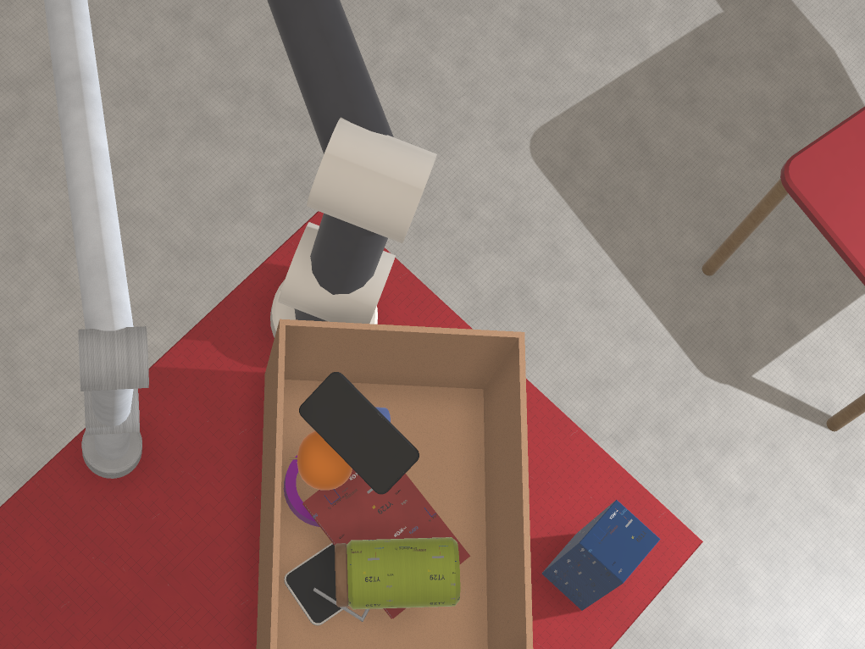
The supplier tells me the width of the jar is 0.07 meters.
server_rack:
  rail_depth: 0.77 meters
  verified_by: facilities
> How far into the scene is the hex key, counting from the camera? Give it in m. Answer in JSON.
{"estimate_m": 1.8}
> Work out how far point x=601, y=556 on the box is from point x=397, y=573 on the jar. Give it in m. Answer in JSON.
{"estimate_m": 0.21}
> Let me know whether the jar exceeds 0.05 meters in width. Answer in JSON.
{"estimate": true}
